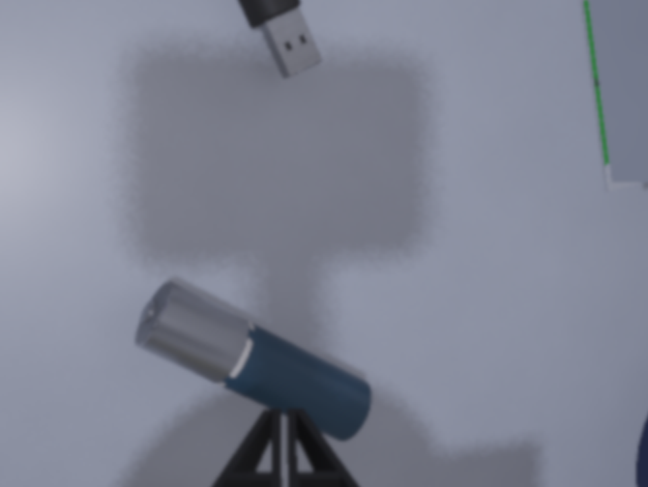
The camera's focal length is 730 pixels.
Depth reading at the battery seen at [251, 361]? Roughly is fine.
Roughly 14 cm.
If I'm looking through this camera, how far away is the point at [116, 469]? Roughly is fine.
15 cm or so.
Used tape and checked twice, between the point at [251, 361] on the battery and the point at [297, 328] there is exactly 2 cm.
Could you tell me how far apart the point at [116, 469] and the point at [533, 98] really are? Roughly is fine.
I get 12 cm.
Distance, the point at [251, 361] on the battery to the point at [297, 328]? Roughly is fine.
2 cm, as you mentioned.
